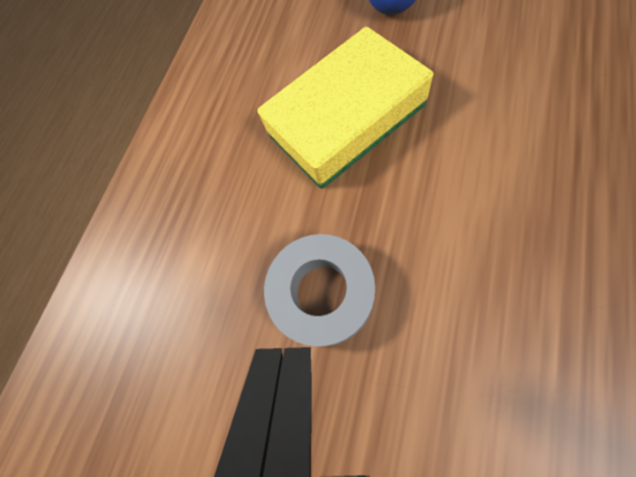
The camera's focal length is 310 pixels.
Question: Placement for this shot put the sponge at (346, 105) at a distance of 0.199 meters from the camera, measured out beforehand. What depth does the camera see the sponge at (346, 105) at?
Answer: 0.199 meters

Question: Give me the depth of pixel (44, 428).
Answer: 0.191 meters

